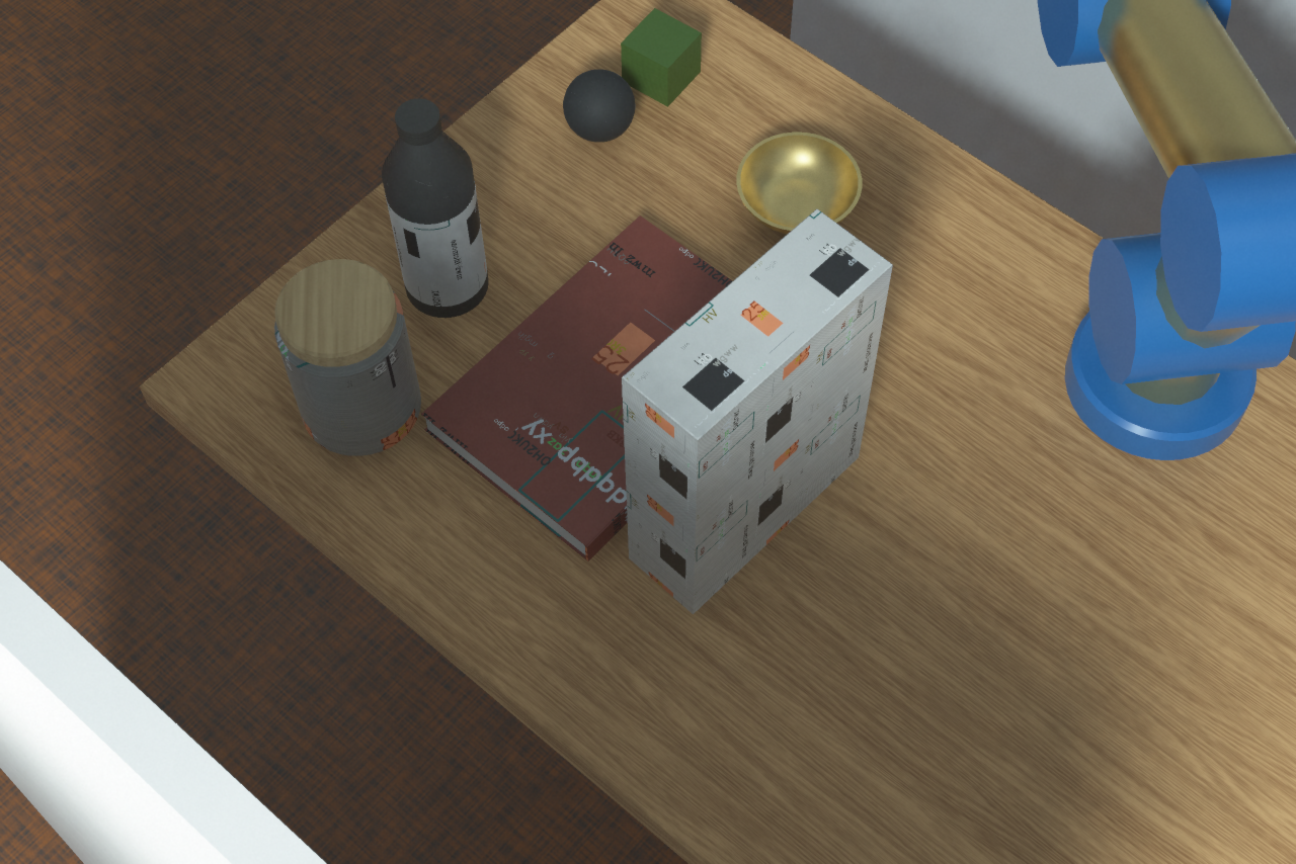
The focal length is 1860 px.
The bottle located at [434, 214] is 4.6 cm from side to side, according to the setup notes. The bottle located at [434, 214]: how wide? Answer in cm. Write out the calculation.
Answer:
Real size ≈ 4.6 cm (given)
Answer: 4.6 cm
